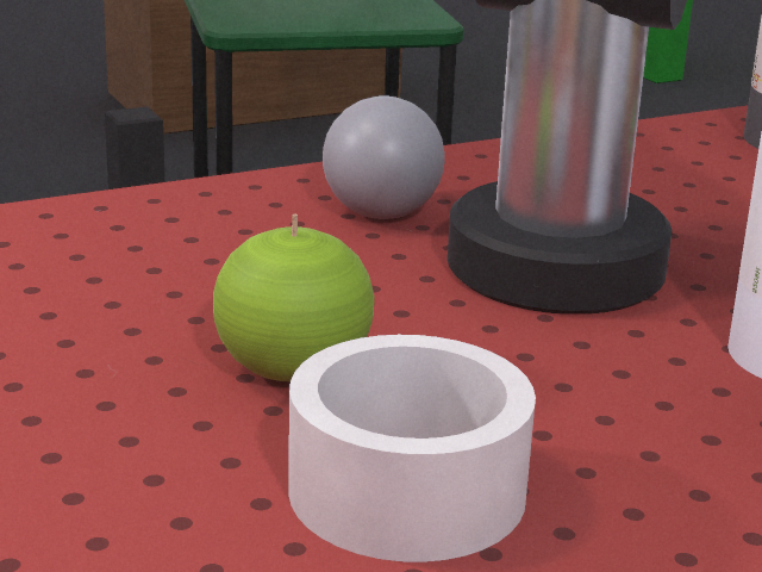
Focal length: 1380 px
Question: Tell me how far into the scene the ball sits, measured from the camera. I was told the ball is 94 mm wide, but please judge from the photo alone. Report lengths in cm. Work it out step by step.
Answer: Actual size ≈ 7.2 cm
Edge pixels: (329, 184), (438, 130)
Size in pixels = √((438 − 329)² + (184 − 130)²) = 122 px
Distance from the camera = focal length × actual size ÷ size in pixels = 1380 × 7.2 ÷ 122 = 81.4 cm
